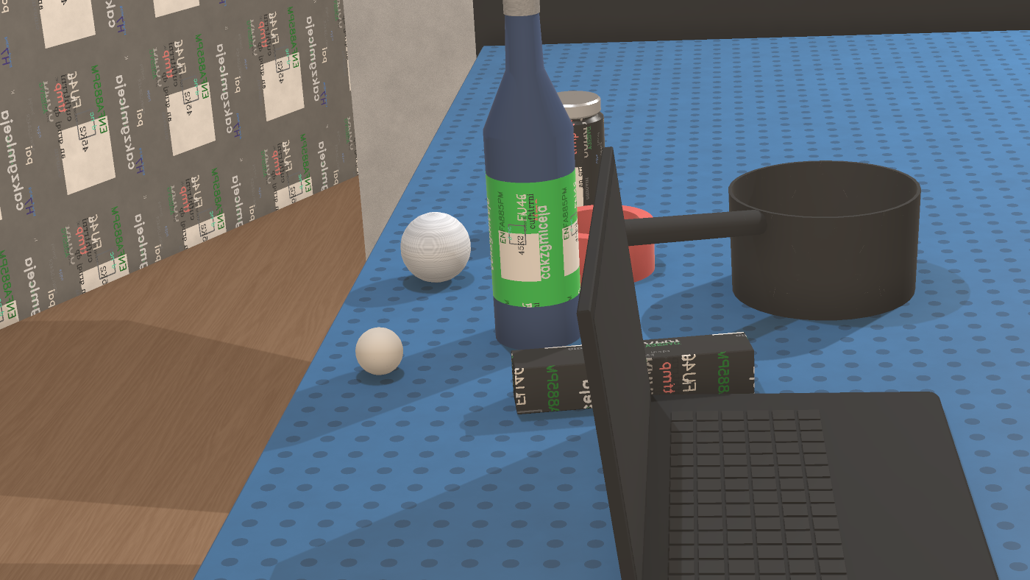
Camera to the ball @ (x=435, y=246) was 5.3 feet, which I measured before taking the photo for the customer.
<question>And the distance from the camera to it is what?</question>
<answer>5.3 feet</answer>
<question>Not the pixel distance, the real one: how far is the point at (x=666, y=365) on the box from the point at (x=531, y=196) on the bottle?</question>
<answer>around 0.6 feet</answer>
